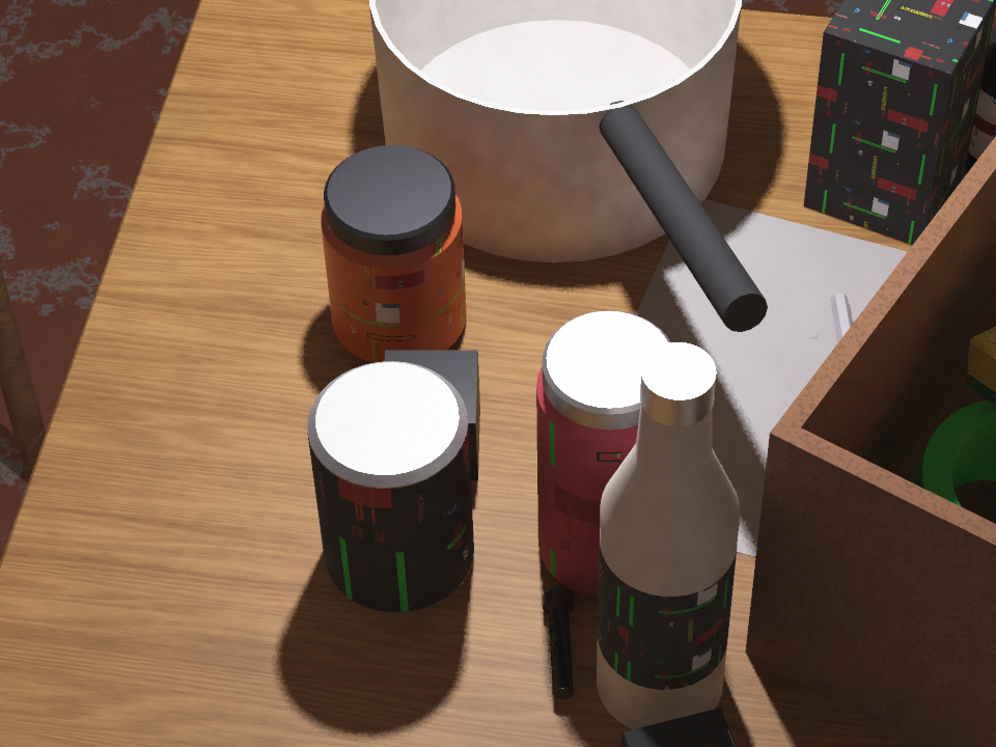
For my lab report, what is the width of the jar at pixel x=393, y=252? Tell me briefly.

Roughly 7.1 centimetres.

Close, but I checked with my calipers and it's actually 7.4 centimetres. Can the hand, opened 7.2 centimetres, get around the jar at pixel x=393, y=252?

no

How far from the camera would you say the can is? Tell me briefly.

Depth: 112.3 centimetres.

